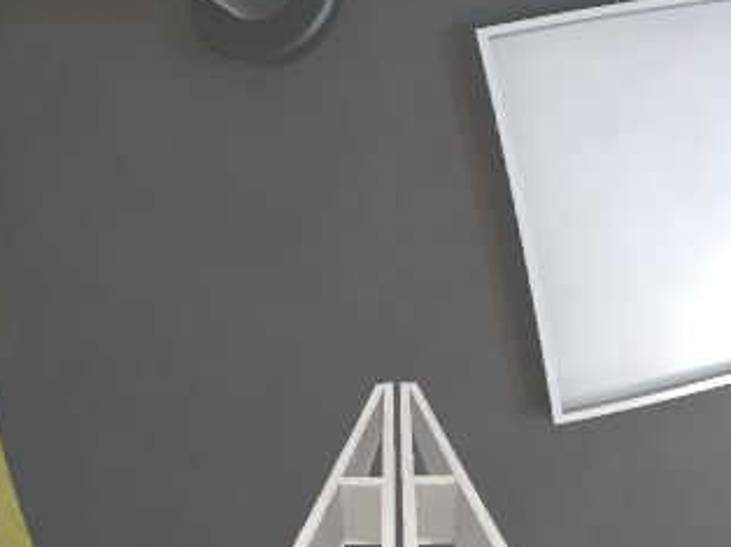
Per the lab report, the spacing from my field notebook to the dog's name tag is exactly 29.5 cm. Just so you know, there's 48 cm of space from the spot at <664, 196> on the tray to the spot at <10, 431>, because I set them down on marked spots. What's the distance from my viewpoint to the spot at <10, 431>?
Measured from the camera, the spot at <10, 431> is 40.1 cm away.

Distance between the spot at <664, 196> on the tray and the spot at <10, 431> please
The straight-line distance between the spot at <664, 196> on the tray and the spot at <10, 431> is 48 cm.

